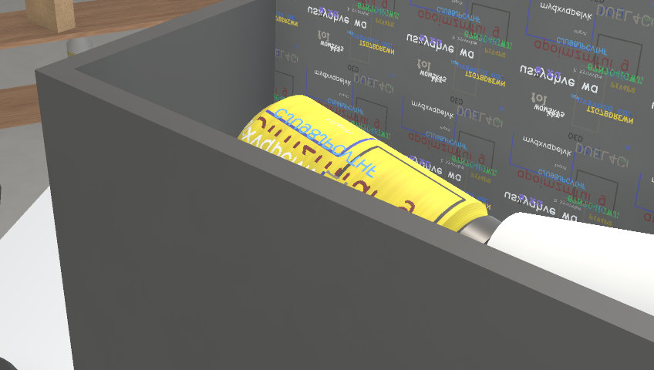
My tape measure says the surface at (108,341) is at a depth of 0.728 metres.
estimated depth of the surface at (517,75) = 0.656 metres
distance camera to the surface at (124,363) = 0.725 metres
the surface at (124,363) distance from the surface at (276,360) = 0.159 metres
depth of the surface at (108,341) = 0.728 metres
